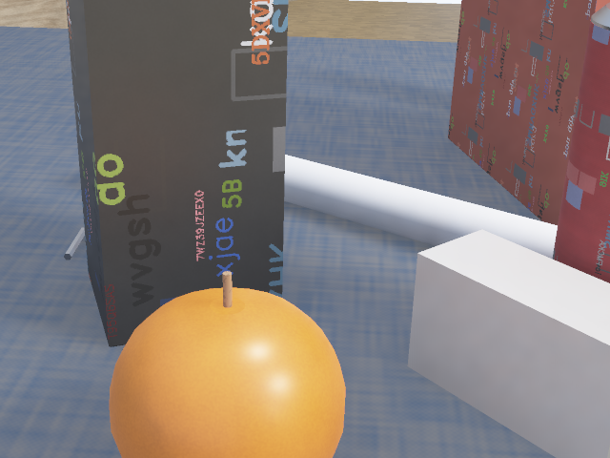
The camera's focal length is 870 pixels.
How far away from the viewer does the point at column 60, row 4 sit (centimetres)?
358.2 centimeters
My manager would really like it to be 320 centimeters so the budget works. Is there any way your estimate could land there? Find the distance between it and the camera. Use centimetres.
358.2 centimeters
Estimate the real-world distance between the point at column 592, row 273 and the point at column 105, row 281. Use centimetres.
17.6 centimeters
